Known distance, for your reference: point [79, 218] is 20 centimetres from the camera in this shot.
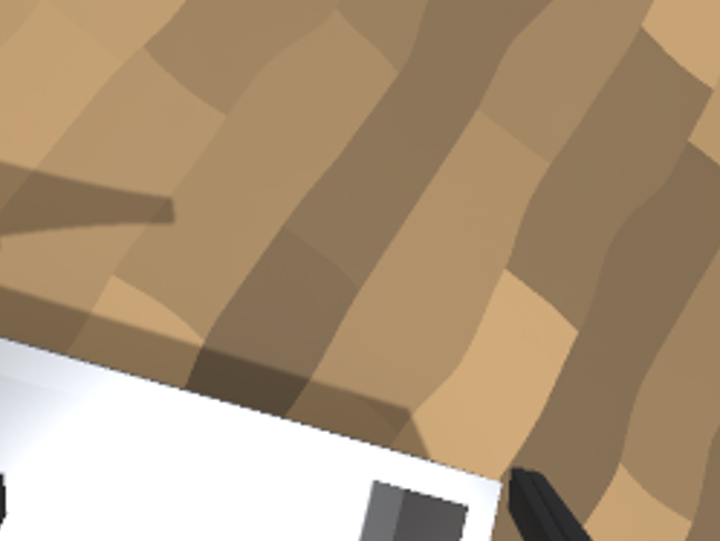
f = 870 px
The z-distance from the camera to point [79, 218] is 20 centimetres.
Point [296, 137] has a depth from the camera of 22 centimetres.
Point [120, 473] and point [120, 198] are 6.3 centimetres apart.
